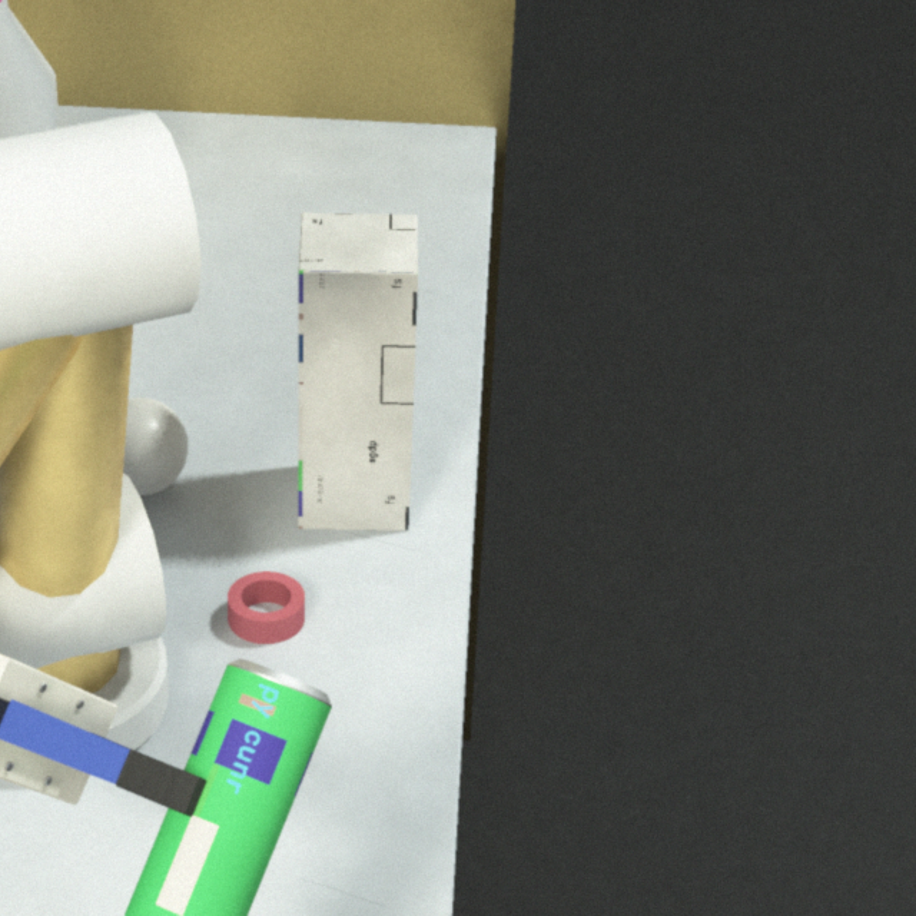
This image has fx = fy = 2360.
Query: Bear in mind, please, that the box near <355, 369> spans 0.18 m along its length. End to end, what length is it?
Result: 0.18 m
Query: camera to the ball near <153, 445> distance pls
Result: 1.32 m
